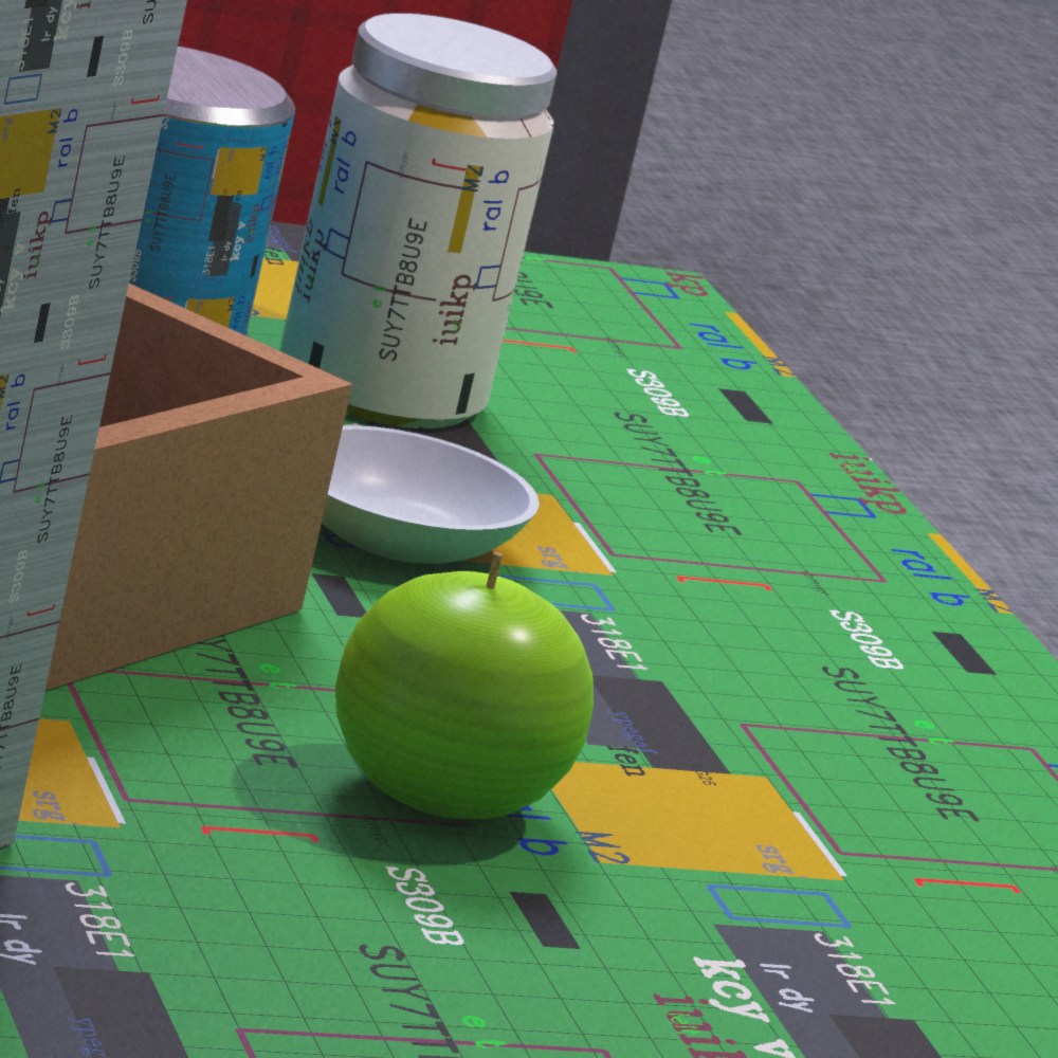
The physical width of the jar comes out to 7 centimetres.
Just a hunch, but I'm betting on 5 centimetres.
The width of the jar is 7 centimetres.
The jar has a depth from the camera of 162 centimetres.
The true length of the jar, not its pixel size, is 14 centimetres.
